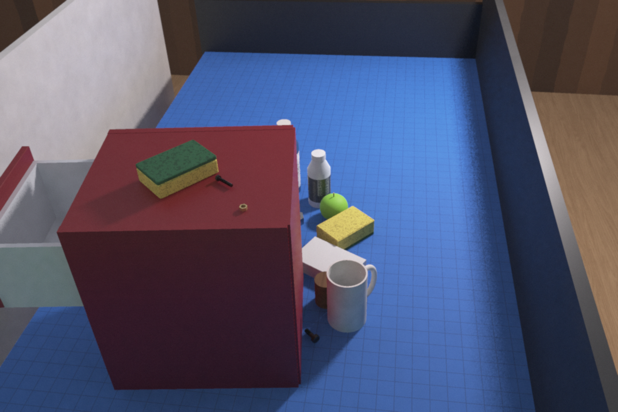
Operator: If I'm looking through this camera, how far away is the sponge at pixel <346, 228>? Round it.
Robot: 1.25 m
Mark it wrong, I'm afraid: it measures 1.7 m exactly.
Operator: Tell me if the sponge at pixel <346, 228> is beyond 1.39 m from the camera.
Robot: Yes
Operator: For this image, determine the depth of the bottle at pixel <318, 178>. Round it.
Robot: 1.79 m
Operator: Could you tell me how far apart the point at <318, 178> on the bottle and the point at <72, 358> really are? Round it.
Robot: 0.8 m
